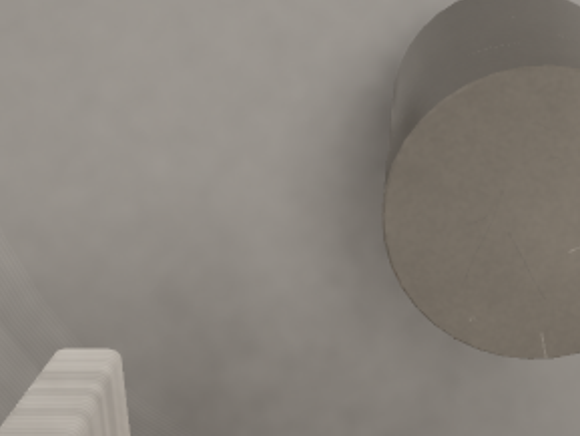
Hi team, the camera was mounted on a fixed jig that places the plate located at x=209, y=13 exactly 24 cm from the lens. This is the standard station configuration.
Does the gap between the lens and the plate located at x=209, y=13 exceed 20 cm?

Yes.

